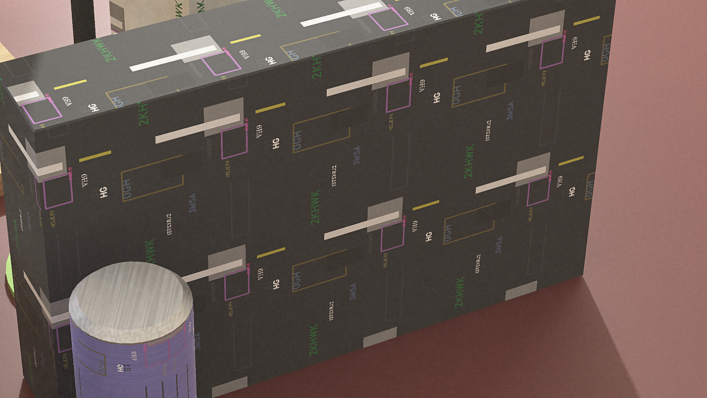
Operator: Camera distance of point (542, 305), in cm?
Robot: Around 106 centimetres.
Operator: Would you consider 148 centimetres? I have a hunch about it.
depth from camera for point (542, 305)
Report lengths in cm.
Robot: Around 106 centimetres.
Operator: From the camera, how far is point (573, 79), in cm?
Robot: Around 99 centimetres.
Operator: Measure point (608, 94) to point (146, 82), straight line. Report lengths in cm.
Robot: Around 42 centimetres.
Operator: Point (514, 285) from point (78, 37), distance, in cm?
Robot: Around 27 centimetres.
